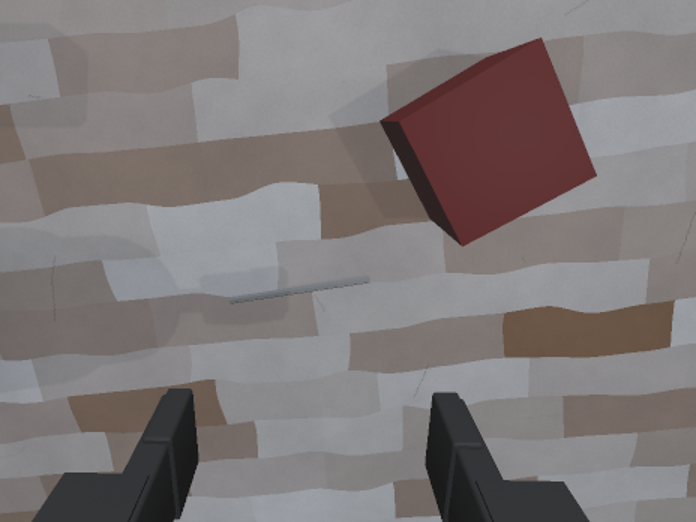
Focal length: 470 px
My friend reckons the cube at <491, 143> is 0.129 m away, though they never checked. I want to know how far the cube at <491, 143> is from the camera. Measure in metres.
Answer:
0.166 m
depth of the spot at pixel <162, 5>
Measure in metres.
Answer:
0.189 m
